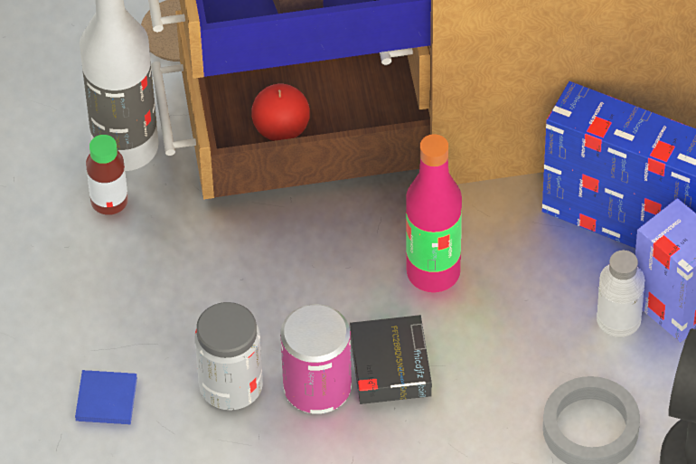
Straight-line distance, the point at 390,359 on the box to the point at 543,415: 0.18m.
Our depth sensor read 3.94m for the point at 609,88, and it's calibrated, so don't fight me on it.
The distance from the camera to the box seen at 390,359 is 3.87m.
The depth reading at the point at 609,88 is 3.94m.
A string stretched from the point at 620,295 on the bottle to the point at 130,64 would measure 0.59m.
